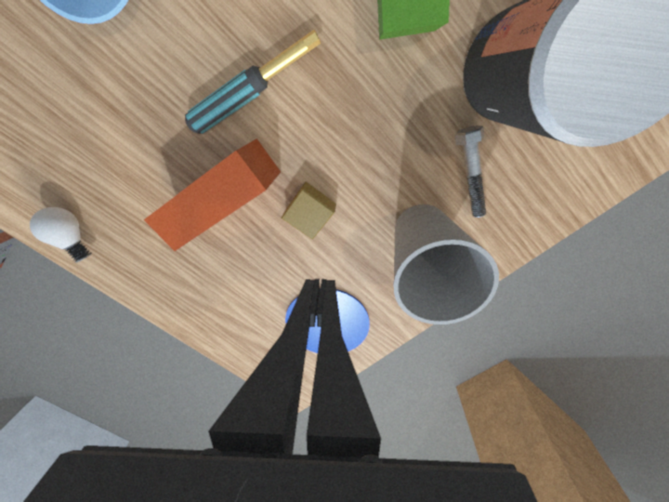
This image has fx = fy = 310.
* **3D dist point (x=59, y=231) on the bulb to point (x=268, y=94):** 23 cm.
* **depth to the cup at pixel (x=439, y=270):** 27.1 cm.
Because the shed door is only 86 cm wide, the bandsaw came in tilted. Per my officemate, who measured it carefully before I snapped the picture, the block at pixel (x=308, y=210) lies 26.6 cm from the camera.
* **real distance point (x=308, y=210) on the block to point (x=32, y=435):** 204.8 cm.
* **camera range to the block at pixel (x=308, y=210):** 26.6 cm.
